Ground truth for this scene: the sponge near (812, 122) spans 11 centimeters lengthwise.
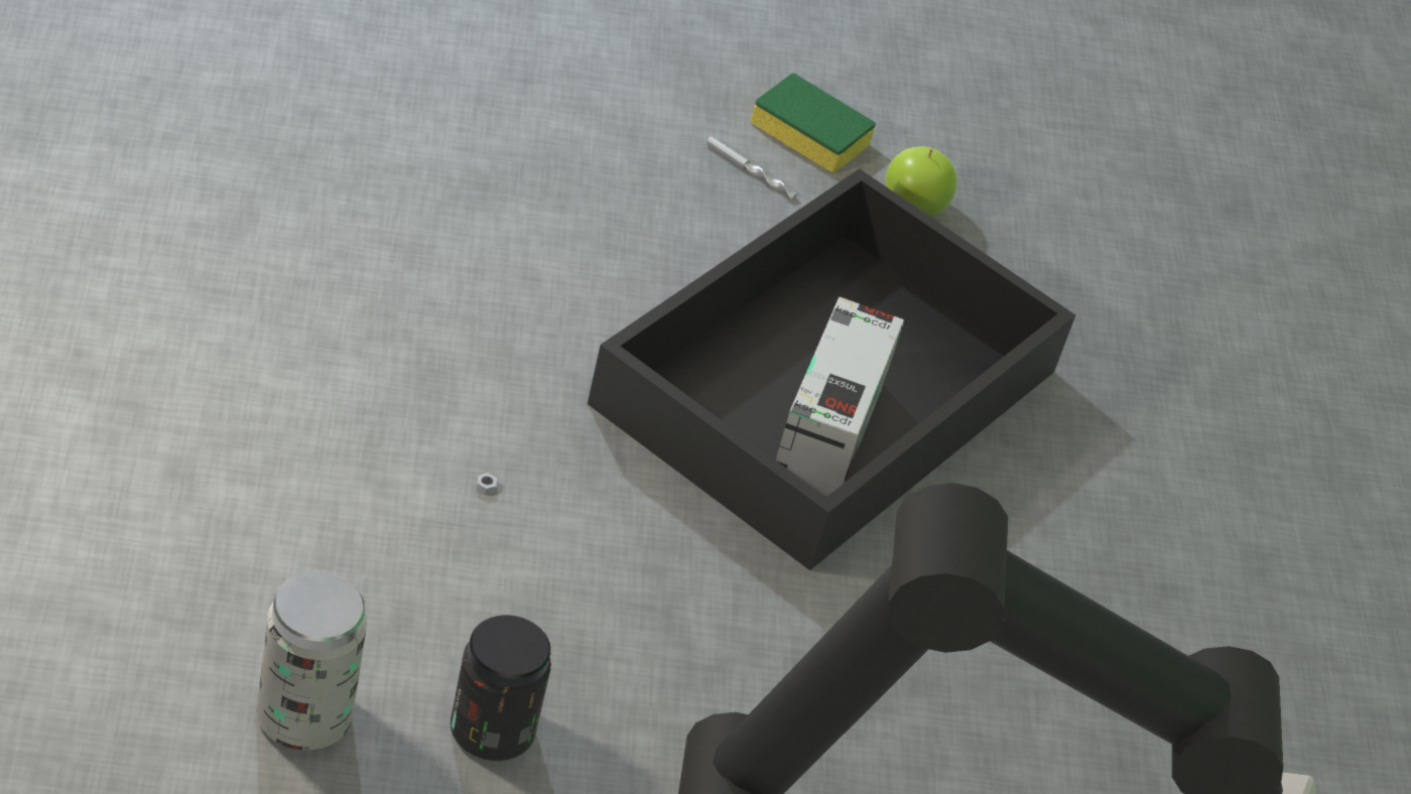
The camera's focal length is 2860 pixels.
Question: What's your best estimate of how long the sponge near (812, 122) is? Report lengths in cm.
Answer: 11 centimeters

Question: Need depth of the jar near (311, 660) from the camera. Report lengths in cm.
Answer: 208 centimeters

